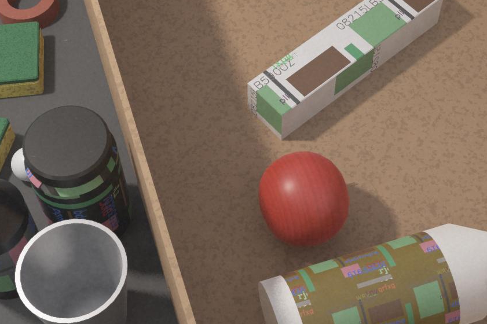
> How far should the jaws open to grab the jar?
Something like 6.2 cm.
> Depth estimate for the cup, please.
Its depth is about 67.6 cm.
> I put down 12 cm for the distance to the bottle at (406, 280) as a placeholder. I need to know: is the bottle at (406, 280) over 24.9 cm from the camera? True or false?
true
